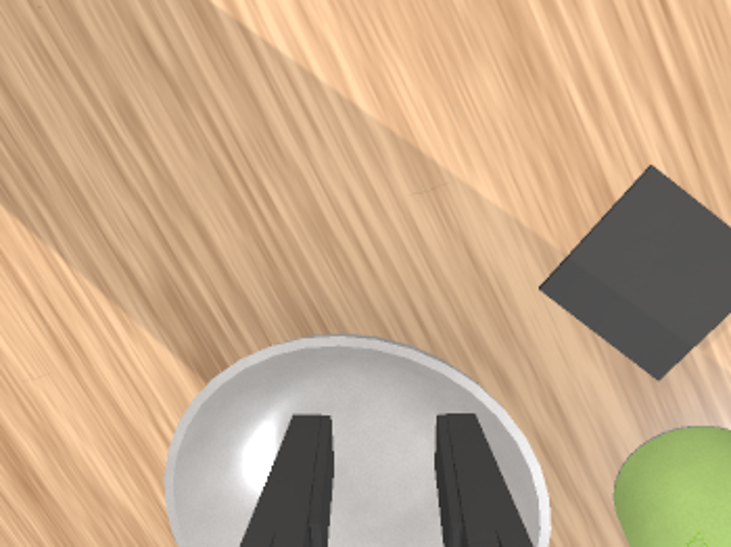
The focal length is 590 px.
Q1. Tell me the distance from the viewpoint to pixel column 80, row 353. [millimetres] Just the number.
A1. 221

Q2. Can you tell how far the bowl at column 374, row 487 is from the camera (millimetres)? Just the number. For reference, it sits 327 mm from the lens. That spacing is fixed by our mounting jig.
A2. 327

